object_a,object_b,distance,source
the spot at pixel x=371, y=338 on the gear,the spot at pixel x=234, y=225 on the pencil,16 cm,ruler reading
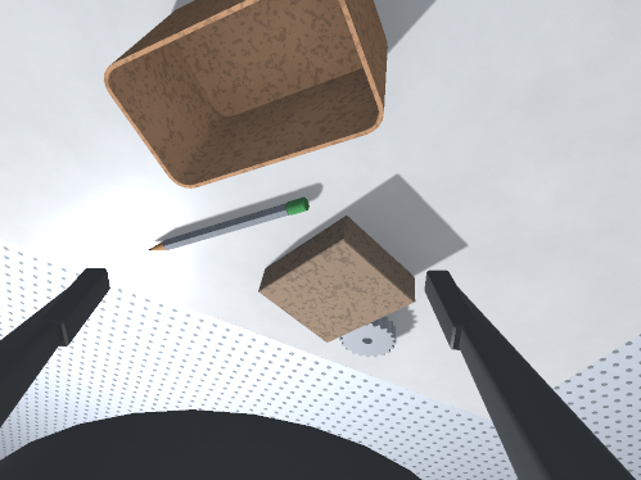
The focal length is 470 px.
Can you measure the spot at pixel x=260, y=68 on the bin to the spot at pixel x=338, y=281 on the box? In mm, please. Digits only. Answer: 162
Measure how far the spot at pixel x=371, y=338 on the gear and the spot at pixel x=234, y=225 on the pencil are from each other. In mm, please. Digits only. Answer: 160
